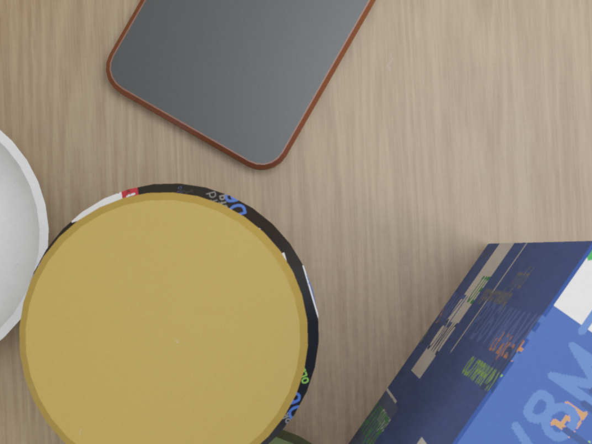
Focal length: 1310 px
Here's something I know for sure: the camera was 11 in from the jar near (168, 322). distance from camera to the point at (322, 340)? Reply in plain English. That's 15.5 in.
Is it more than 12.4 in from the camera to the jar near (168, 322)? no
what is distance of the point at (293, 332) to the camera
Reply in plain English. The depth is 11 in.
